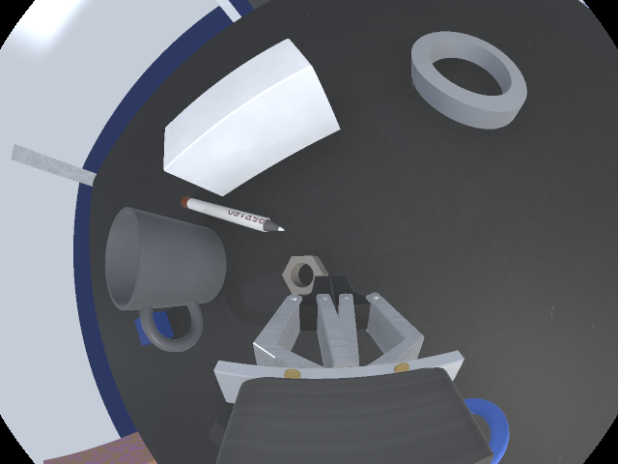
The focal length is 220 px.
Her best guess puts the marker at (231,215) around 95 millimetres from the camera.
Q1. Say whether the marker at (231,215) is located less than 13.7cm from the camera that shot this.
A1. No

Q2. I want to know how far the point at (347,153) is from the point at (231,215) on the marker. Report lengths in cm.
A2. 10.6

